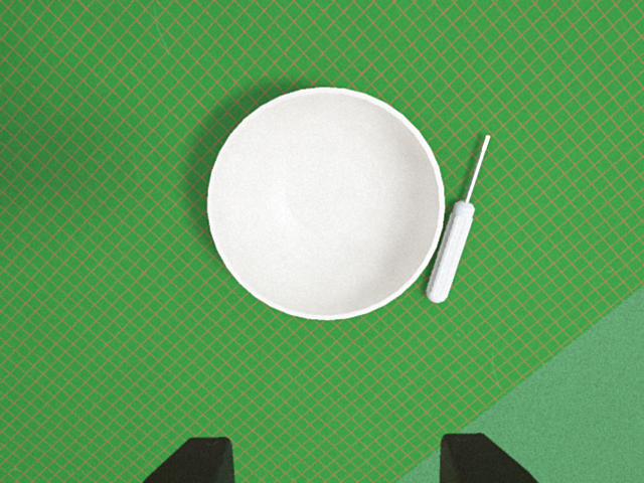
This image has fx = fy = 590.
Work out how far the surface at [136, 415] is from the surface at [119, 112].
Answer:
242 millimeters
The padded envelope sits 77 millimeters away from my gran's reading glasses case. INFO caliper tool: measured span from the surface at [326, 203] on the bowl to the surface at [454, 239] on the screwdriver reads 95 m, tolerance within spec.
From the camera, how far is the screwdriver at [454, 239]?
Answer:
421 millimeters
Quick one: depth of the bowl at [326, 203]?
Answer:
427 millimeters
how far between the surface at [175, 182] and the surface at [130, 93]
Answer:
69 millimeters
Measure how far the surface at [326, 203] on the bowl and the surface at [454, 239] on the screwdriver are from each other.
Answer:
It looks closer to 95 millimeters, so I'd double-check that 95 m.
